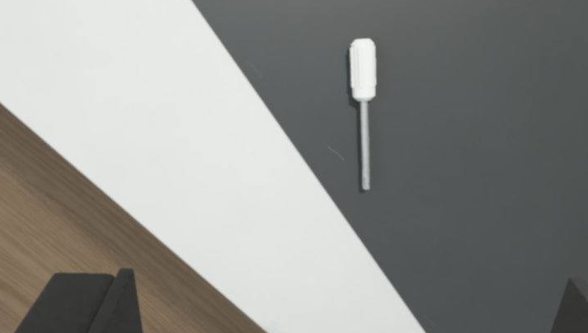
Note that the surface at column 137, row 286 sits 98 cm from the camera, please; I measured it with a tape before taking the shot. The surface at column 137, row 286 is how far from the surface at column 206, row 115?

about 80.2 cm

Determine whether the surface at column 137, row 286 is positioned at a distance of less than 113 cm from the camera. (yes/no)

yes

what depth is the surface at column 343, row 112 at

about 27.6 cm

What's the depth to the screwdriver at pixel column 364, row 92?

about 26.1 cm

